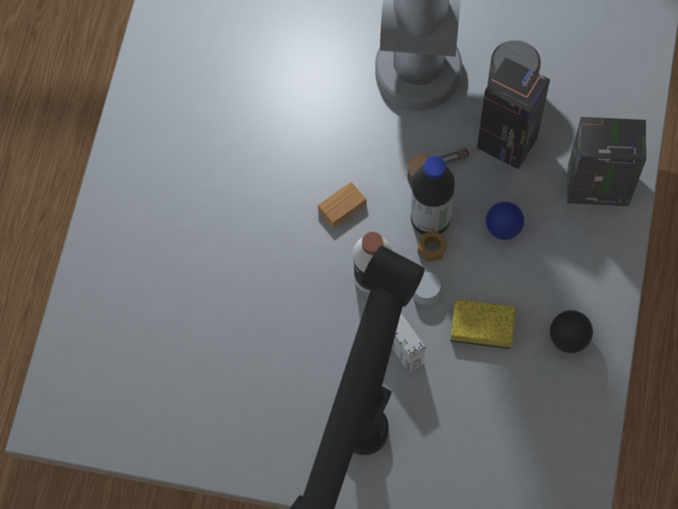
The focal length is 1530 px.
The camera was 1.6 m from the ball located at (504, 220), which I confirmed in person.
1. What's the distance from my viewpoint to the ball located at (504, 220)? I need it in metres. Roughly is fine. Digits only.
1.6
